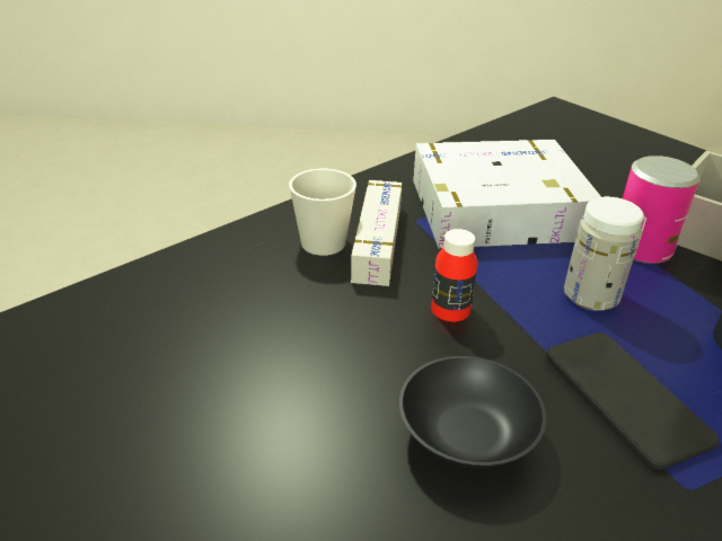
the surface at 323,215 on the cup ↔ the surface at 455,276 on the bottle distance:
17.7 centimetres
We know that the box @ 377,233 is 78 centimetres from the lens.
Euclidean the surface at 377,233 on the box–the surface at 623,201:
26.8 centimetres
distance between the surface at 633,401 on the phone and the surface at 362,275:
30.7 centimetres
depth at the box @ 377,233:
78 centimetres
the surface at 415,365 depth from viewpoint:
66 centimetres
